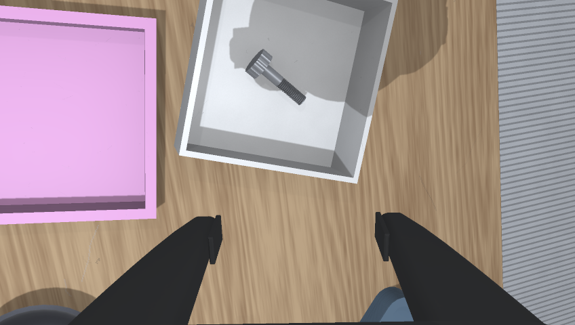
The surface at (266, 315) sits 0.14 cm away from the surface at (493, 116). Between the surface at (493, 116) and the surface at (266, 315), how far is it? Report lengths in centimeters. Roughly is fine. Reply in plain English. That 0.14 cm doesn't fit this picture. I'd estimate 25 cm.
